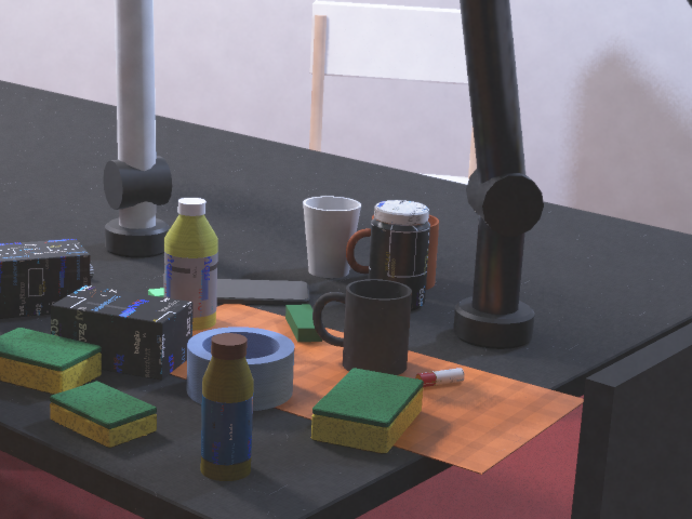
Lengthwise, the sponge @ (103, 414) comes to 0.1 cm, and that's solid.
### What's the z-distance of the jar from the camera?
around 1.59m

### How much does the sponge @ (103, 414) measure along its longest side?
I think there's been a mix-up: it looks like 0.1m, not 0.1 cm.

